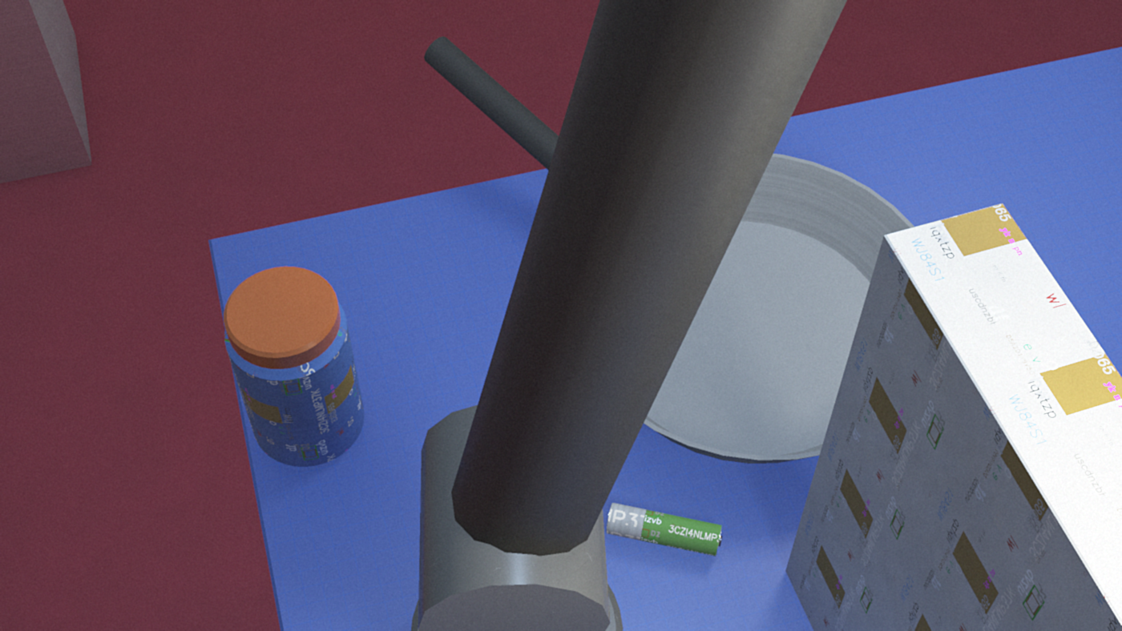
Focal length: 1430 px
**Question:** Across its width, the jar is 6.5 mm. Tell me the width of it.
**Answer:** About 6.5 centimetres, going by the photo. Is 6.5 mm a typo?

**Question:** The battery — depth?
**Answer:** Around 82.1 centimetres.

